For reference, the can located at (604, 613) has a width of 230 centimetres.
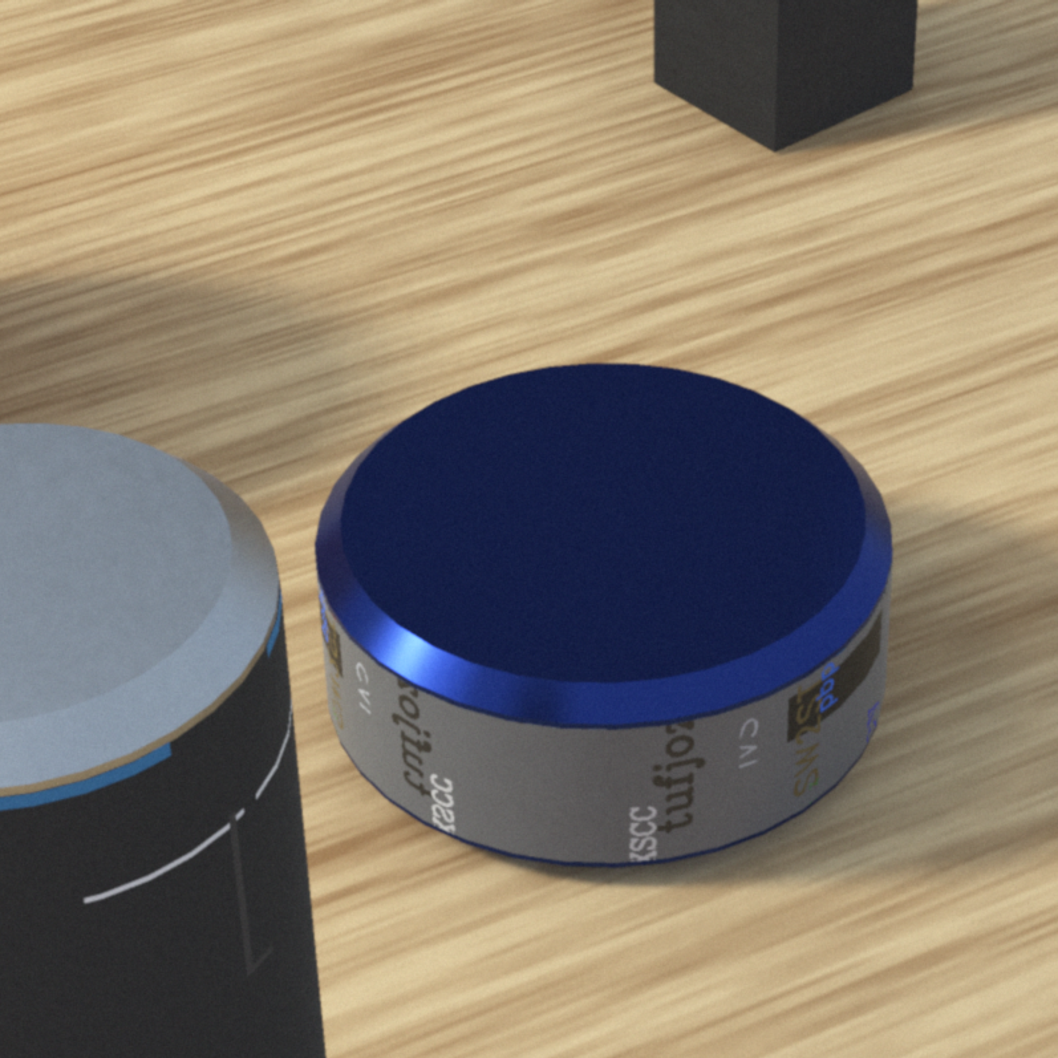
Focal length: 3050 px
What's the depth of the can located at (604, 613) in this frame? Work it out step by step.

230 centimetres can't be right, so I'll go by the picture.
Actual span ≈ 8.2 cm
Endpoints: (323, 639), (889, 590)
Span in the image = √((889 − 323)² + (639 − 590)²) = 568 px
Distance = focal length × actual span / span in the image = 3050 × 8.2 / 568 = 44.0 cm
